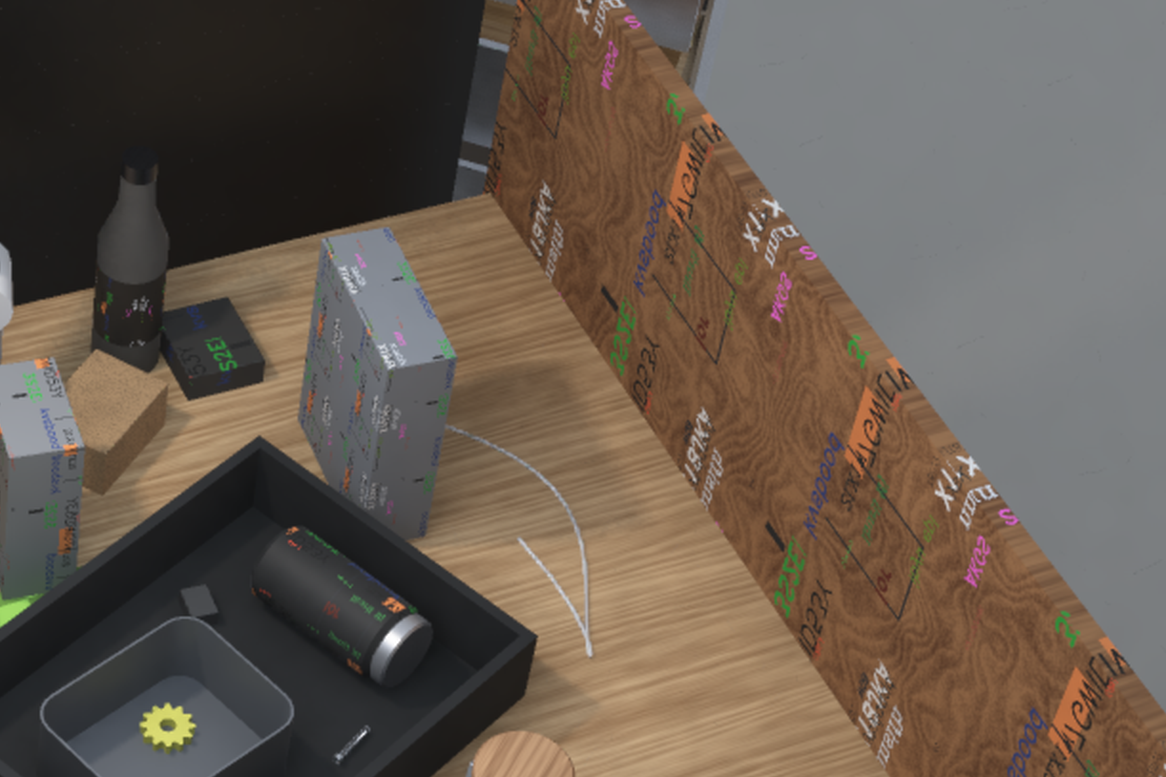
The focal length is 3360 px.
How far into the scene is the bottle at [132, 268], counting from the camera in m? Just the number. 2.82
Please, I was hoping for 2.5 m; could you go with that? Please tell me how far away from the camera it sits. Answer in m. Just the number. 2.82
